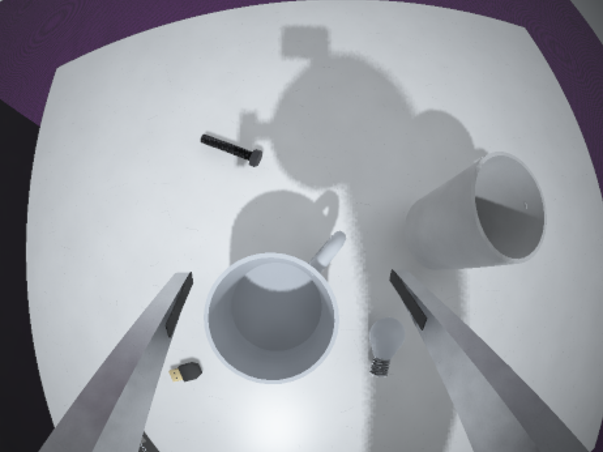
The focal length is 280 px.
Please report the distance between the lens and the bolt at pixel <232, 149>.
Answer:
approximately 256 millimetres
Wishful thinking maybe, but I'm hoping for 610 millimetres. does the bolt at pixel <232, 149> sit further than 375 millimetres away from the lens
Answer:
no
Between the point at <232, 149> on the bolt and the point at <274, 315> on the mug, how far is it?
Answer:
approximately 157 millimetres
